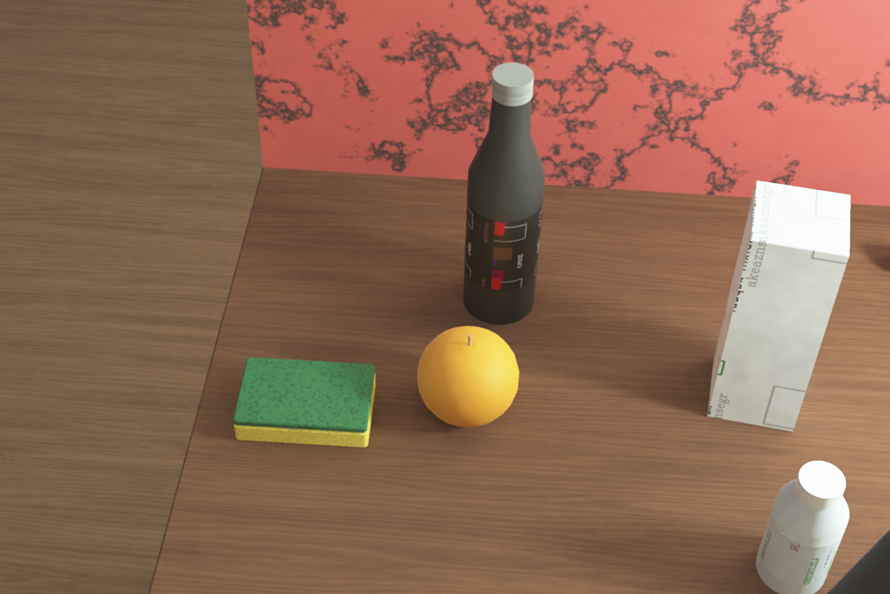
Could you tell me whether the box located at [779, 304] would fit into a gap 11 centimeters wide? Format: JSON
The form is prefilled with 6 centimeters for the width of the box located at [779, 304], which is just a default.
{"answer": true}
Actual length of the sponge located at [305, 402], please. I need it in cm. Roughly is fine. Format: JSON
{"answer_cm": 10}
